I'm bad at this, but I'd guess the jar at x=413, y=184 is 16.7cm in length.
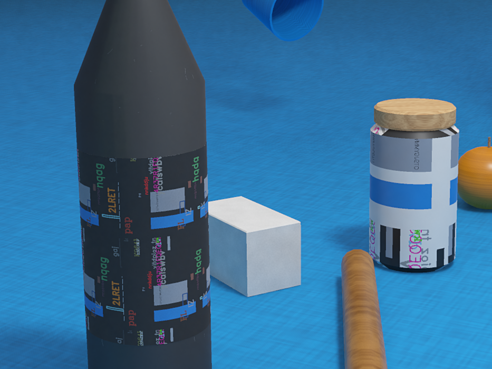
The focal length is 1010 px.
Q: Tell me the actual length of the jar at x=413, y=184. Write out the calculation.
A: Distance ≈ 79.3 cm
Edge pixels: (412, 272), (415, 98)
Apparent size = √((415 - 412)² + (272 - 98)²) = 174 px
True size = distance · apparent size / focal length = 79.3 · 174 / 1010 = 13.7 cm
